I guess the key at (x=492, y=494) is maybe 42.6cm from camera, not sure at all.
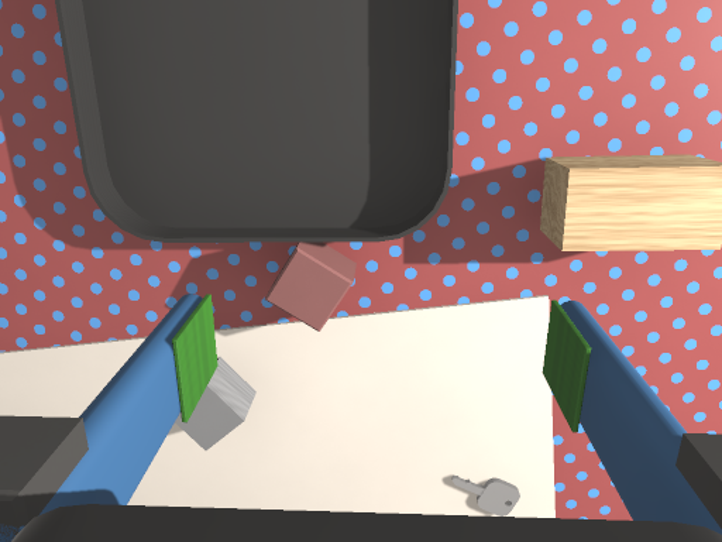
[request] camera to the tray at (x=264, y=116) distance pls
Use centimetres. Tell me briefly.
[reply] The camera is 27.2cm from the tray at (x=264, y=116).
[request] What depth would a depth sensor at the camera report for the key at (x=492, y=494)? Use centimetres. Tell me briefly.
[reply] 33.2cm or so.
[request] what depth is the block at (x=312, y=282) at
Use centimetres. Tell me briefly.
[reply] I'd say 26.8cm.
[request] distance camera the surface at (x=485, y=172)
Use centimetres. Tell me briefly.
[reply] 27.9cm, roughly.
